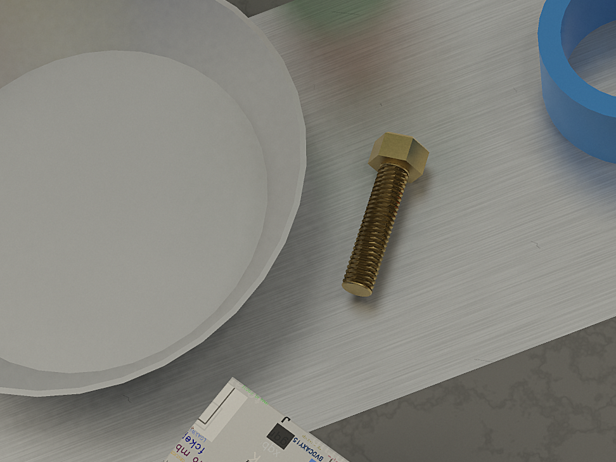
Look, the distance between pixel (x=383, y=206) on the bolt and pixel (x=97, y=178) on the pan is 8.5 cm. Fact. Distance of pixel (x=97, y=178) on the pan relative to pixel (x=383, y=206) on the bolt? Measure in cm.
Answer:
8.5 cm
